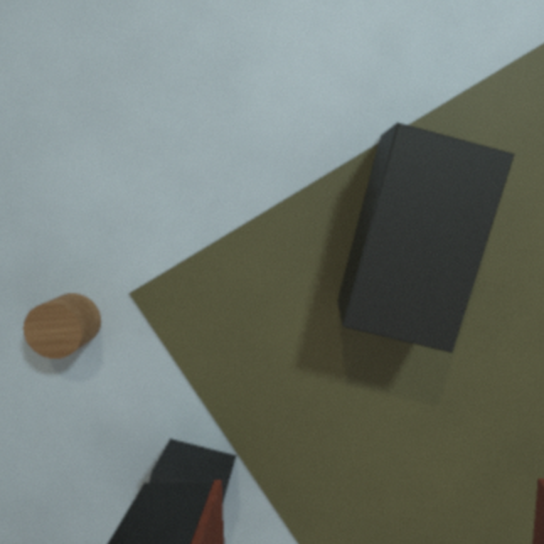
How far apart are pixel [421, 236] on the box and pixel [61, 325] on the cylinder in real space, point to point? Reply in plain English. Straight line: 16.7 cm.
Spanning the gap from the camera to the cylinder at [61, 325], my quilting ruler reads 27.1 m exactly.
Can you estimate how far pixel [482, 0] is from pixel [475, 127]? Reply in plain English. The distance is about 5.4 cm.
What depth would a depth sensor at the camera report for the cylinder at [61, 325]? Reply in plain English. 27.1 m can't be right. It looks like about 27.1 cm.
